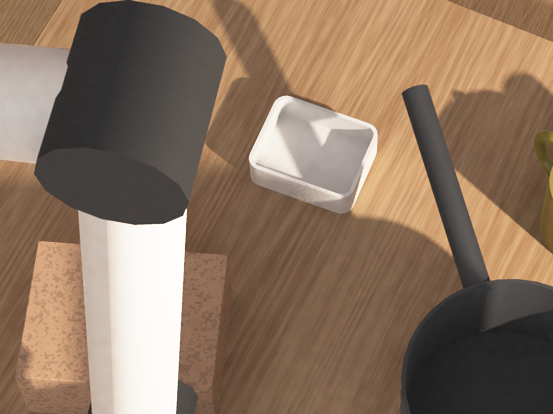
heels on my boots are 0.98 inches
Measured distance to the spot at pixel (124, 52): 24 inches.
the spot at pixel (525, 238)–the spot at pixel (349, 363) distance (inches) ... 5.3
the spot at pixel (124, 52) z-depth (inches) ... 24
